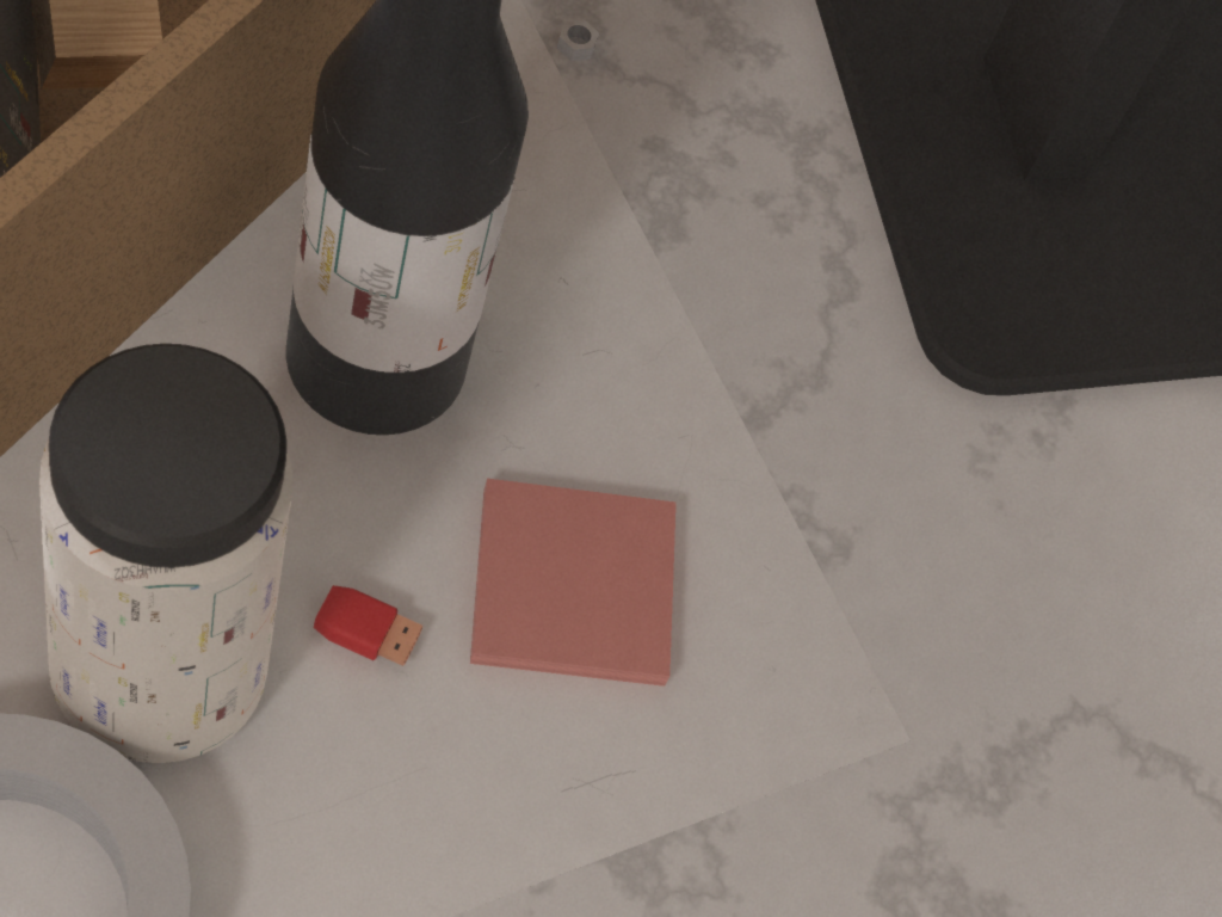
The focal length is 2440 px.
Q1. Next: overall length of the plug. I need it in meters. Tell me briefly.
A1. Probably 0.031 metres.

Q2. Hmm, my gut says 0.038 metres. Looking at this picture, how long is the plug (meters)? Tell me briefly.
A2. 0.031 metres, roughly.

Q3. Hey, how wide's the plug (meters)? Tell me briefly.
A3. Close to 0.018 metres.

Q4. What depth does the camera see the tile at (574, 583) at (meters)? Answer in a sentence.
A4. Its depth is about 0.769 metres.

